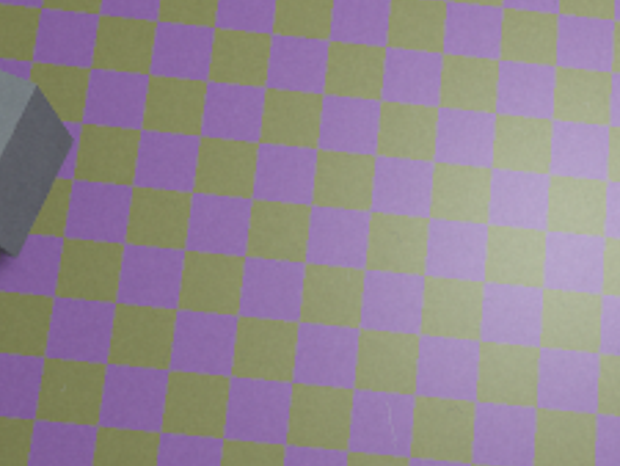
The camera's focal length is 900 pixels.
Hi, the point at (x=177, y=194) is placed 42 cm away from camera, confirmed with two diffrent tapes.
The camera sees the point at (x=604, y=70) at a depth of 44 cm.
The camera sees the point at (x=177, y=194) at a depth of 42 cm.
